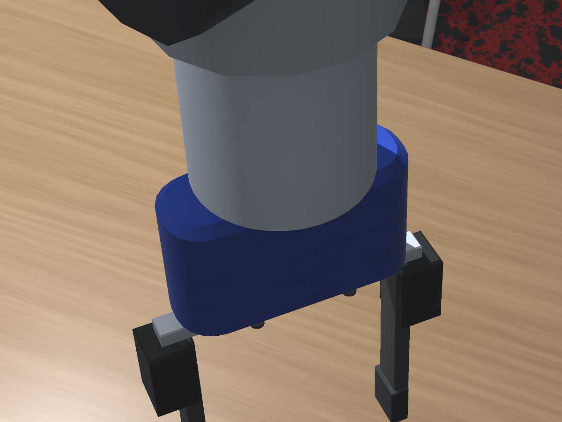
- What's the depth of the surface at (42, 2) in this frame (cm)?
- About 98.9cm
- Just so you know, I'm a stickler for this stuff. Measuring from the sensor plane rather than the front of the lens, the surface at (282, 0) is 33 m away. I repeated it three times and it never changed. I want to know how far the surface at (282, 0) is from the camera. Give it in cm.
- 33 m can't be right. It looks like about 33.3cm.
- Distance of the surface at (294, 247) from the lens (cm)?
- About 42.7cm
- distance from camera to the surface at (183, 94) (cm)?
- About 38.7cm
